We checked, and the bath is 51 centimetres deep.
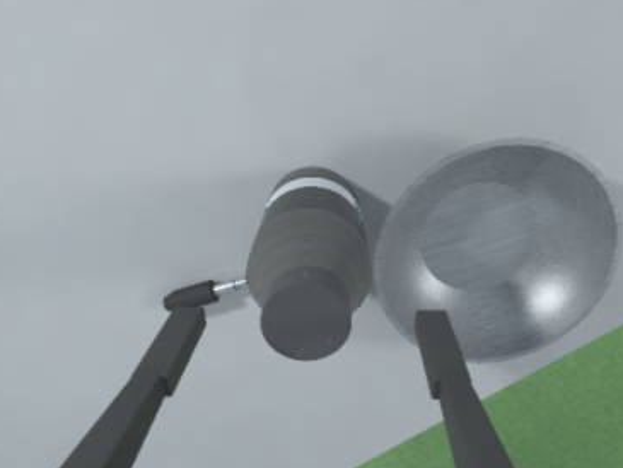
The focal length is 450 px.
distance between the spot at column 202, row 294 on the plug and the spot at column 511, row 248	17.5 centimetres
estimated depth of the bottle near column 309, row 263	15.5 centimetres
